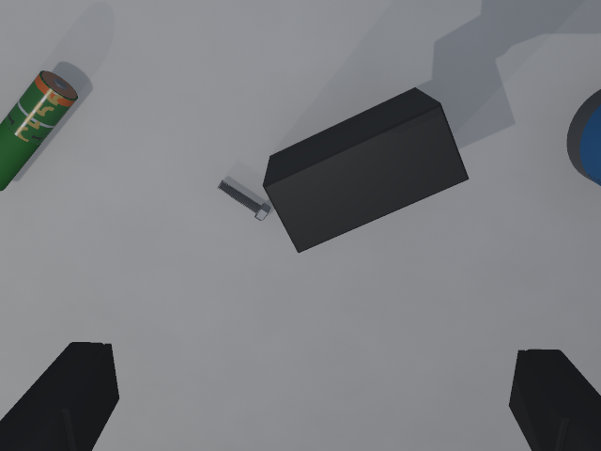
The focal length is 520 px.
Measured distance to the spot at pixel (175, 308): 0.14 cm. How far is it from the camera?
That 0.14 cm doesn't fit this picture. I'd estimate 32.8 cm.

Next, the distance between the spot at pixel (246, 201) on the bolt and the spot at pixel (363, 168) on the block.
approximately 8.6 cm

